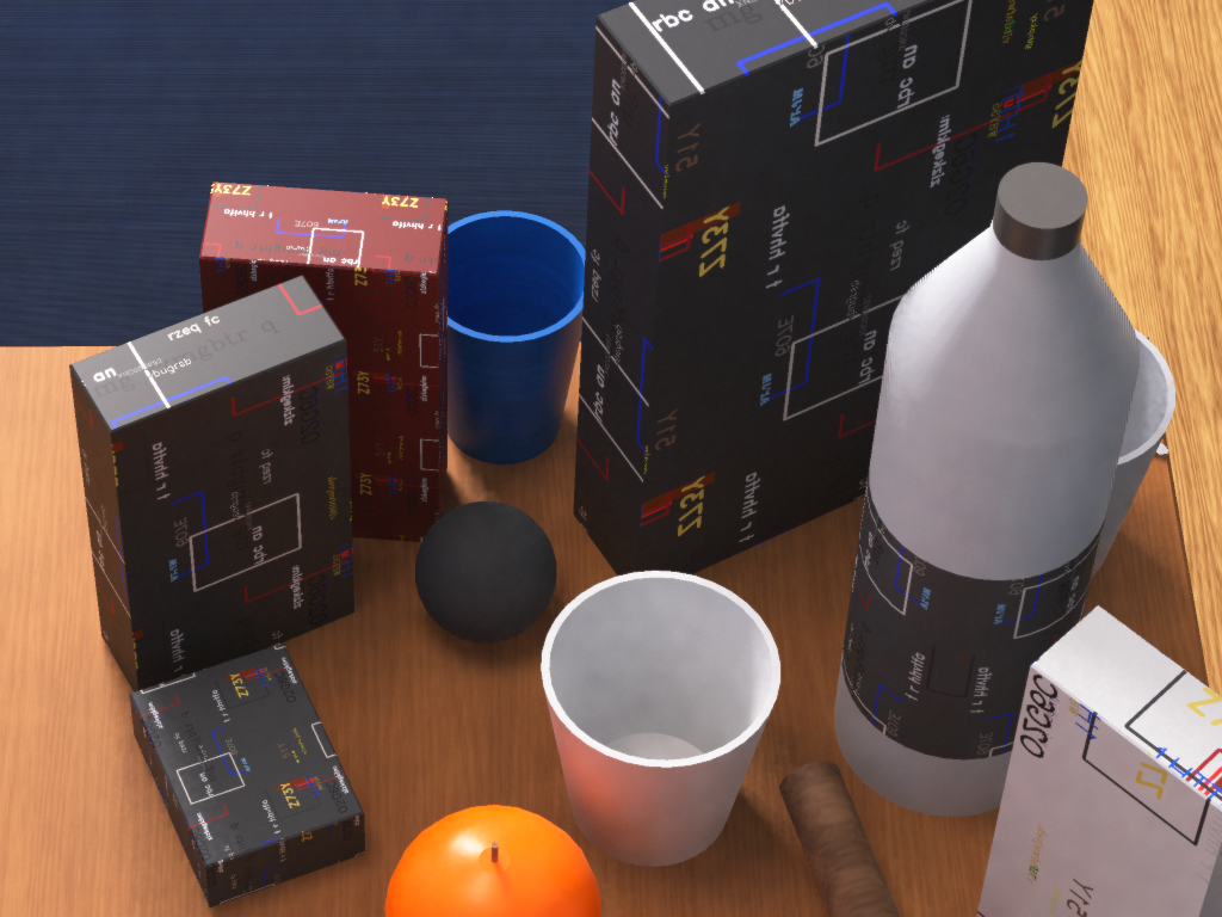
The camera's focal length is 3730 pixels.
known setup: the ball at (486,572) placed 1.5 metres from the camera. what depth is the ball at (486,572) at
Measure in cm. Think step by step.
Distance = 150.0 cm (your figure)
So the depth is 150.0 cm.
